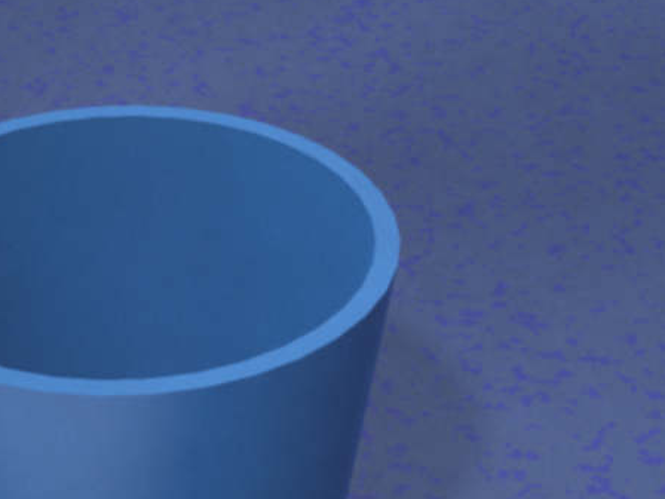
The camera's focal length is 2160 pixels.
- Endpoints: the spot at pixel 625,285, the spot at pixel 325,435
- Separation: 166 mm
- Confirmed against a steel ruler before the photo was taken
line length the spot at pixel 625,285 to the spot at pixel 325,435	166 mm.
